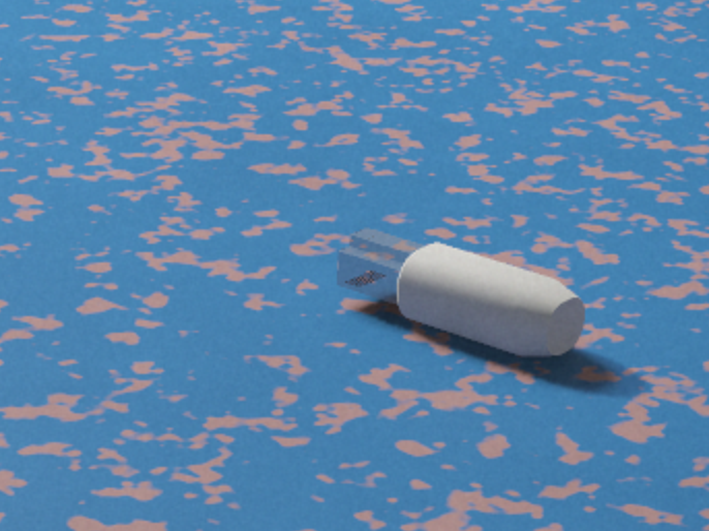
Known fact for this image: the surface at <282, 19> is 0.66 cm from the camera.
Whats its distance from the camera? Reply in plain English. Roughly 0.659 meters. The 0.66 cm figure must have the wrong number or unit.
